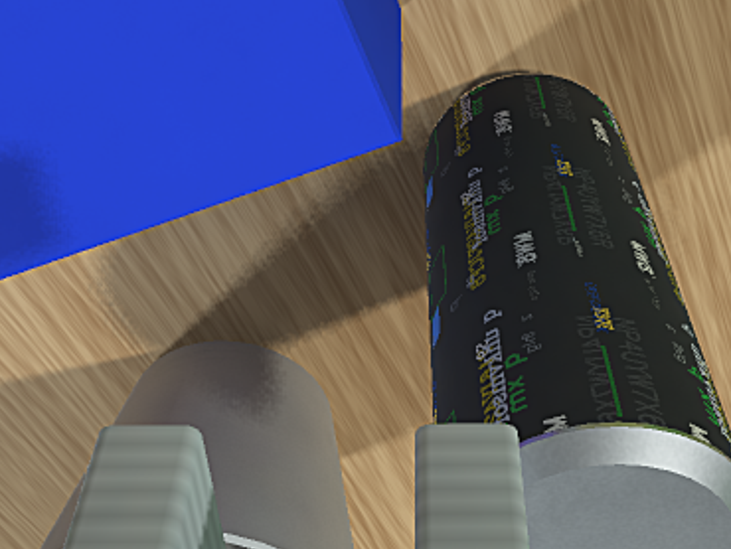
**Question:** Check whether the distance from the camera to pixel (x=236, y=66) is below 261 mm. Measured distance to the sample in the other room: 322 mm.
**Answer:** Yes.

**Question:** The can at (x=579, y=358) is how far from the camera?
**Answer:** Around 165 mm.

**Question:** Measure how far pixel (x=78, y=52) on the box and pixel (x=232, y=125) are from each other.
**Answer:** Around 29 mm.

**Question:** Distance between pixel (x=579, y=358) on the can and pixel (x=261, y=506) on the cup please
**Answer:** Around 110 mm.

